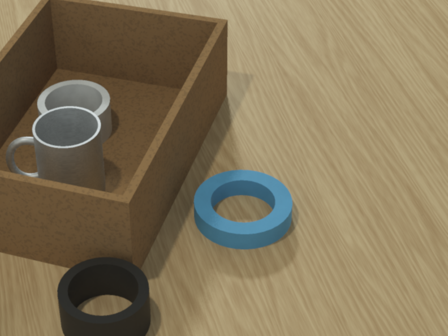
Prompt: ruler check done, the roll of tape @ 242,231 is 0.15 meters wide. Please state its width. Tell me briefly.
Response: The width of the roll of tape @ 242,231 is 0.15 meters.

